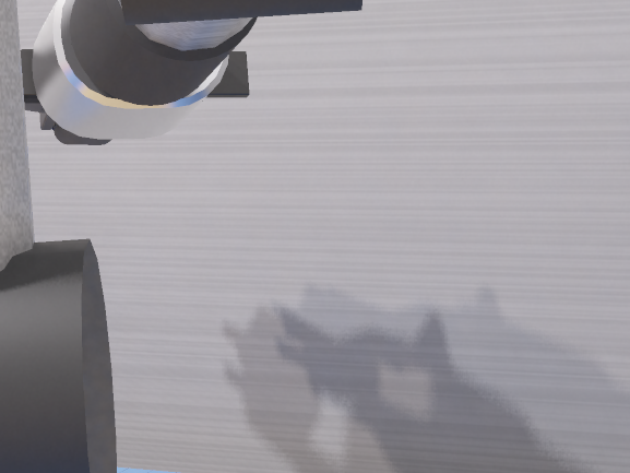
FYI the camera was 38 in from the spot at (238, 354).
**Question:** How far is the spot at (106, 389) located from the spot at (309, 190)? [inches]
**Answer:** approx. 21 in

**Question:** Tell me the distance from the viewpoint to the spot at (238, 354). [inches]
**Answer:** 38 in

